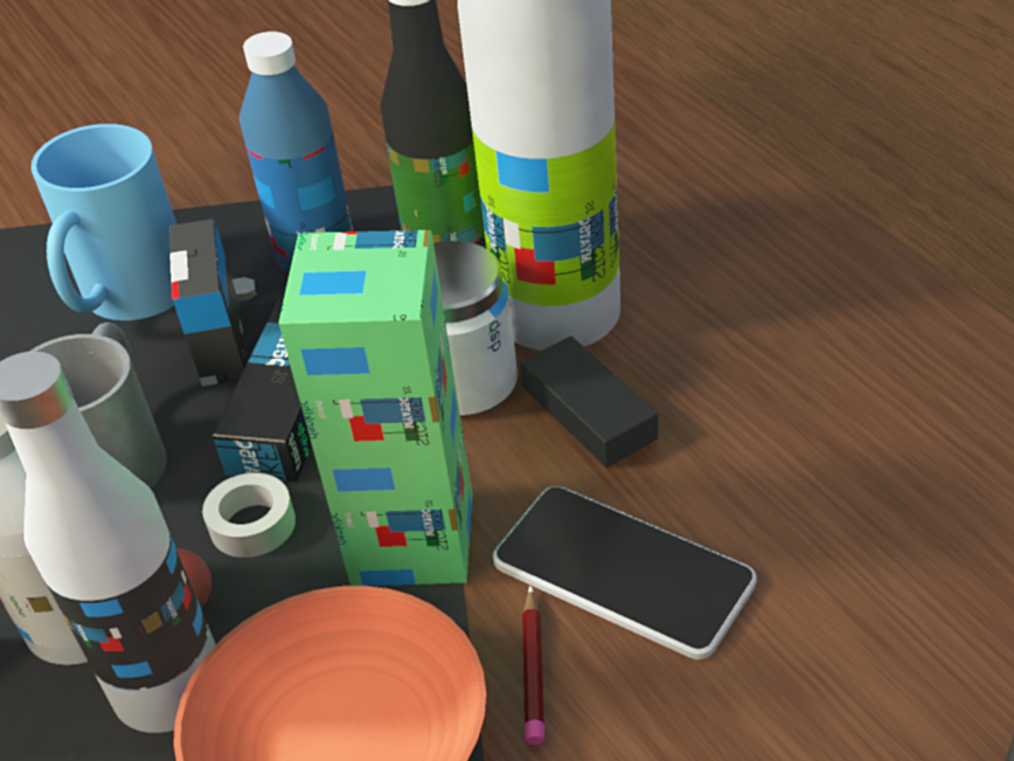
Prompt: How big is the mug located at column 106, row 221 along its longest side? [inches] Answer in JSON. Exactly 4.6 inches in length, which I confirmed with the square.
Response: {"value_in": 4.6}

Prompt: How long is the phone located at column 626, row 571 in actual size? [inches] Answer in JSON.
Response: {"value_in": 5.1}

